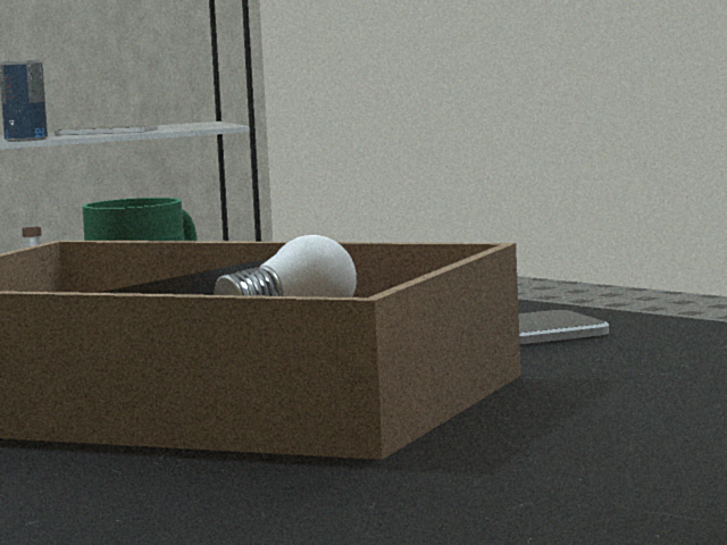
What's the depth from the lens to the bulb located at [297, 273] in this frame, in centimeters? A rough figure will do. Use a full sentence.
The scene depth at the bulb located at [297, 273] is 97 centimetres.

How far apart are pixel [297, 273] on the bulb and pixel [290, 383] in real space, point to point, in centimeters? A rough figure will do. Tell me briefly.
Straight-line distance, pixel [297, 273] on the bulb to pixel [290, 383]: 9 centimetres.

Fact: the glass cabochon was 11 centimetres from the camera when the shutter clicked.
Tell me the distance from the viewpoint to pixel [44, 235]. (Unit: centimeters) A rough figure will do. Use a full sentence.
Seen from the camera, pixel [44, 235] lies at a depth of 521 centimetres.

